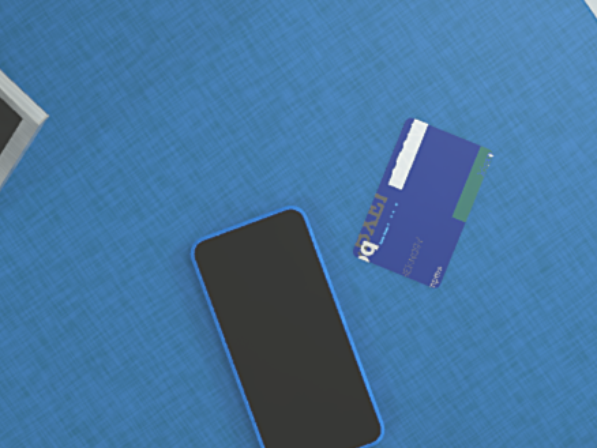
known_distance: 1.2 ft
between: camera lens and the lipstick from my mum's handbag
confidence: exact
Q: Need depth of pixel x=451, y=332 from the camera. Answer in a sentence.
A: Along the camera's viewing axis, pixel x=451, y=332 is 5.7 ft out.
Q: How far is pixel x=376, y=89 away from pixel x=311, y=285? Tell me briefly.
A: Straight-line distance, pixel x=376, y=89 to pixel x=311, y=285: 0.4 ft.
